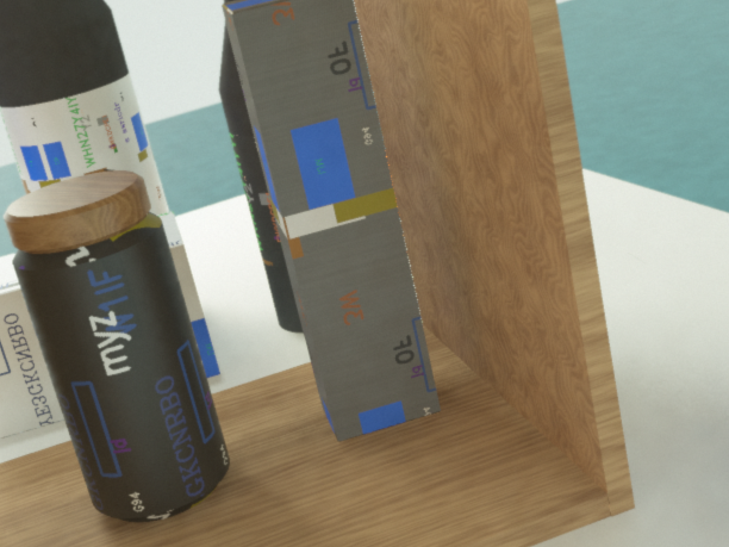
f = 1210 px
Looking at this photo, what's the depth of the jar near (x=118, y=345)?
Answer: 46.2 cm
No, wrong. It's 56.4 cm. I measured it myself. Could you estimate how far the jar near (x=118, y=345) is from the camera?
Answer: 56.4 cm
